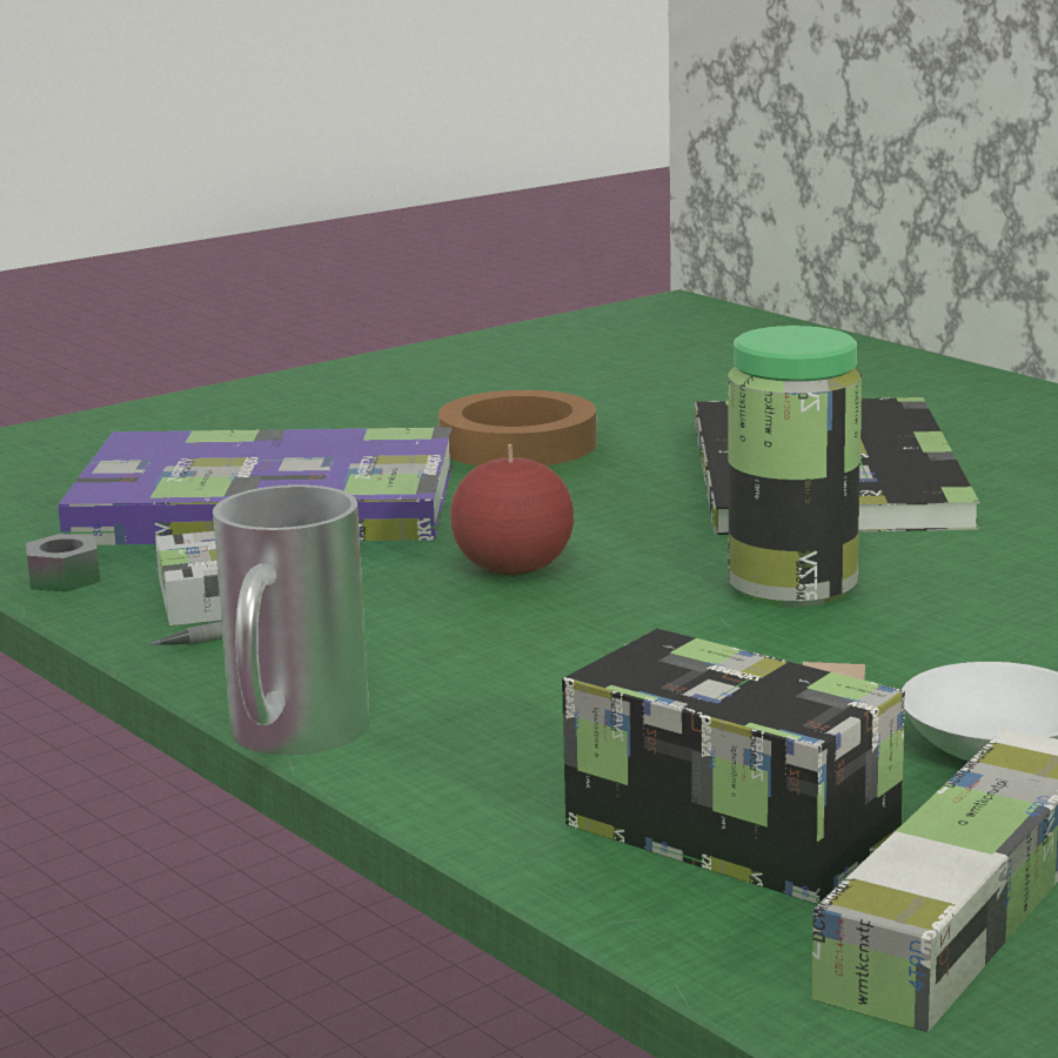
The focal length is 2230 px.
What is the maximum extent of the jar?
154 mm
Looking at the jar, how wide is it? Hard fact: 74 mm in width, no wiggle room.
74 mm
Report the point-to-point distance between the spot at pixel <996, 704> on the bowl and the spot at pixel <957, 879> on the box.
252 mm
